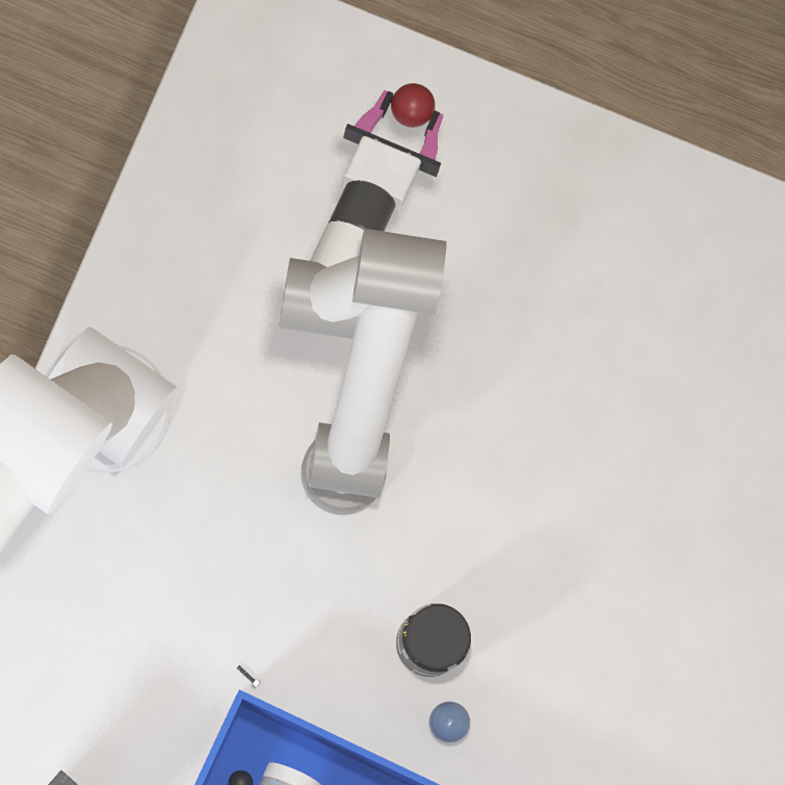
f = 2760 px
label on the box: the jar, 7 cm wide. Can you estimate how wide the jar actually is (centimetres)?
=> 7 cm
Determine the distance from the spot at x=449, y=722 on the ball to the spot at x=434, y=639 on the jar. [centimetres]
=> 9 cm
